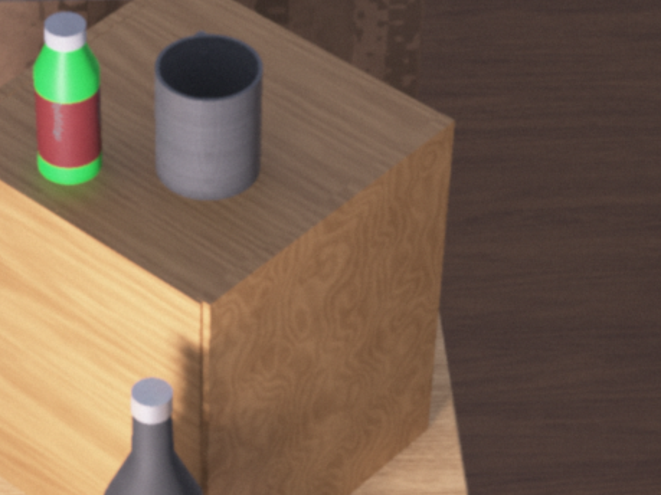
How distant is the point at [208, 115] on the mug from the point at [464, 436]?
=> 1.57m
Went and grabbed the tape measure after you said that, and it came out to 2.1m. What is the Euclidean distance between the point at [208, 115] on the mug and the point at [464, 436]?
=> 2.1m
